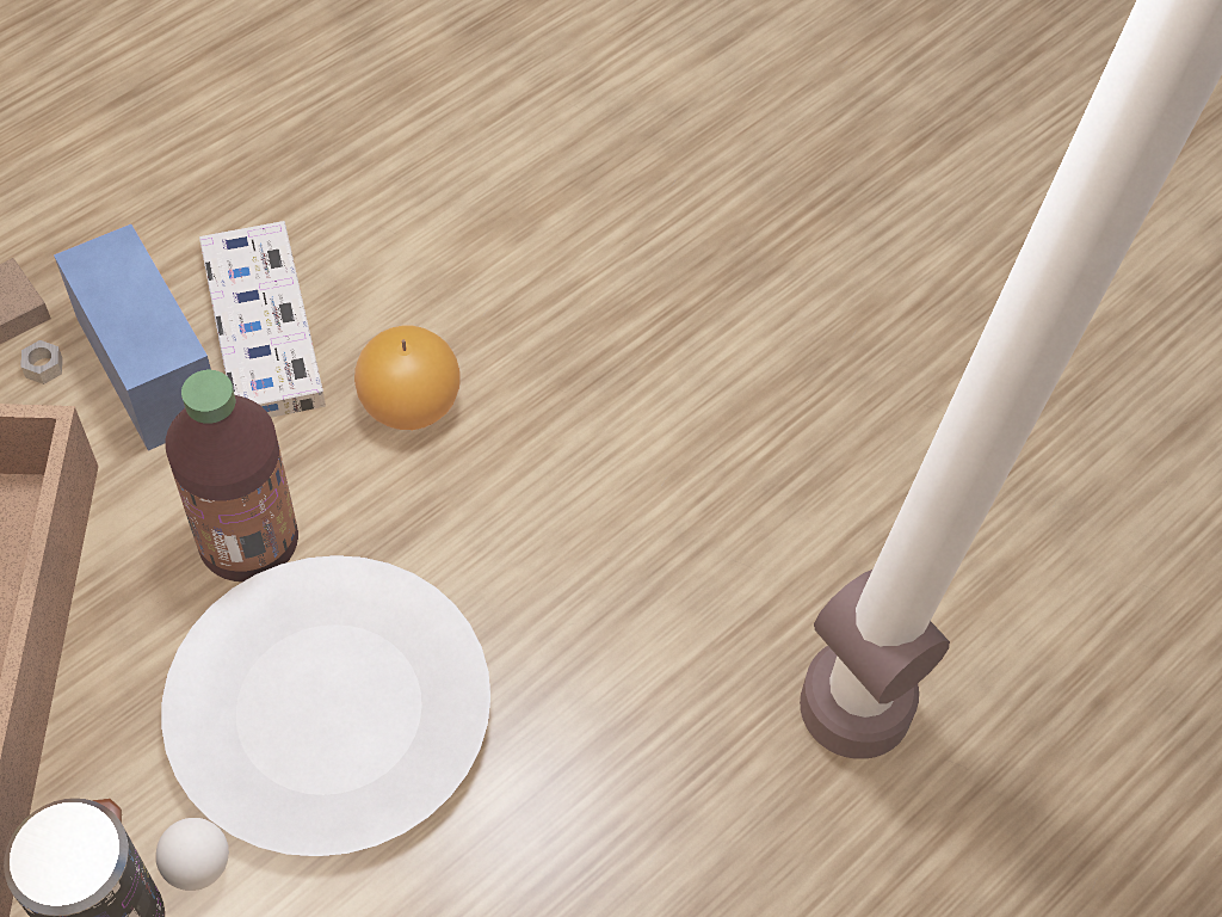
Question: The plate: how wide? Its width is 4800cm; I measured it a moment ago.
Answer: That 4800cm doesn't fit this picture. I'd estimate 20.5cm.

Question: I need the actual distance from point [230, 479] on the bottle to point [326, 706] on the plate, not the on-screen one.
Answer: Approximately 16.3cm.

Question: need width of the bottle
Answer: Approximately 6.5cm.

